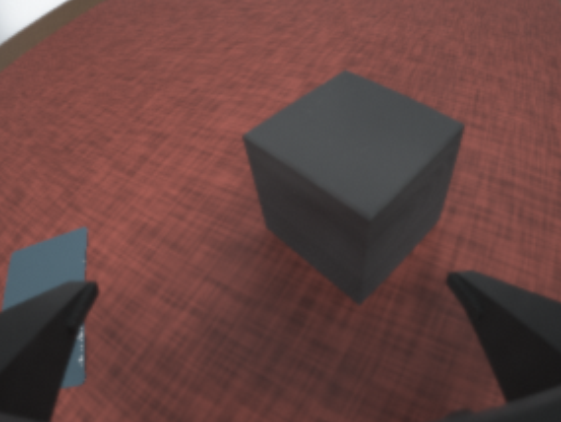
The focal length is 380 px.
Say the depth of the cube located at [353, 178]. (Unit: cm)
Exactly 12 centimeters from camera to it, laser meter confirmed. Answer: 12 centimeters.
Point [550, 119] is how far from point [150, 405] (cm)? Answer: It comes to 29.6 centimeters.
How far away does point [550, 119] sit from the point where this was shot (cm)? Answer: The camera is 21.6 centimeters from point [550, 119].
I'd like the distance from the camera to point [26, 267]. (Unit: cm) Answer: 19.2 centimeters from the camera.
